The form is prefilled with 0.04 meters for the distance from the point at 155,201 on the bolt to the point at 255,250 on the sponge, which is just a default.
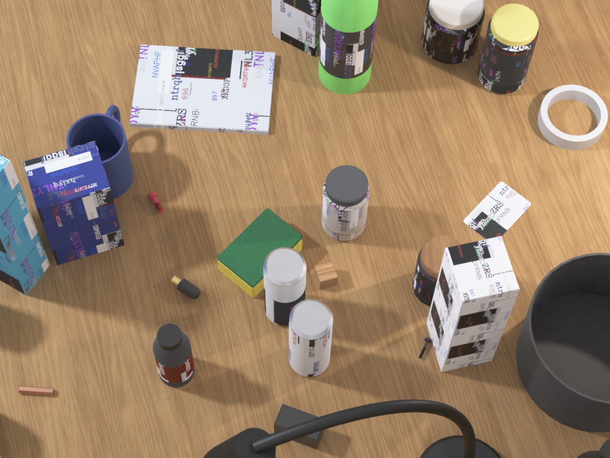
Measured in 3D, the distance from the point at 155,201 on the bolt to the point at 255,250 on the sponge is 0.17 meters.
